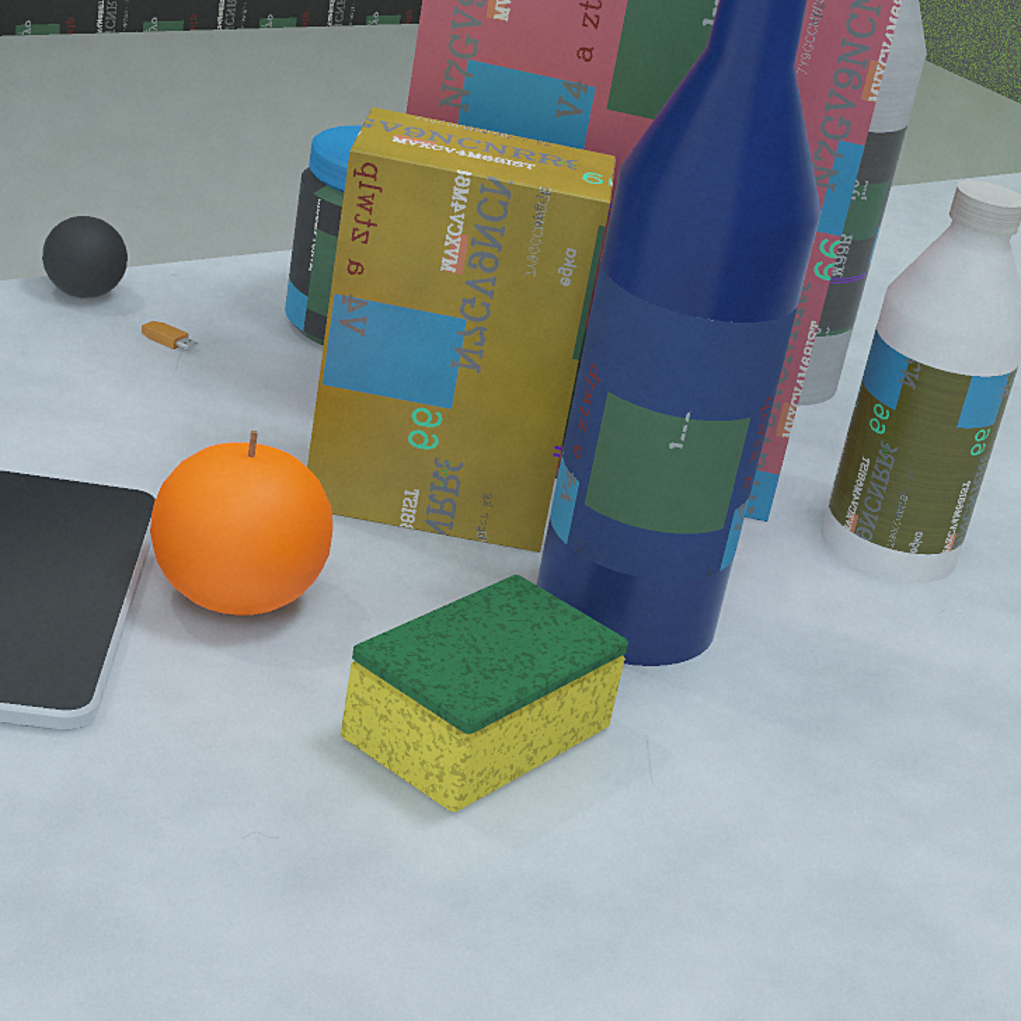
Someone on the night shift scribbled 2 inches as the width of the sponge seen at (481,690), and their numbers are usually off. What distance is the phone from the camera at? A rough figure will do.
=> 29 inches
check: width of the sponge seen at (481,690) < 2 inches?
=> no
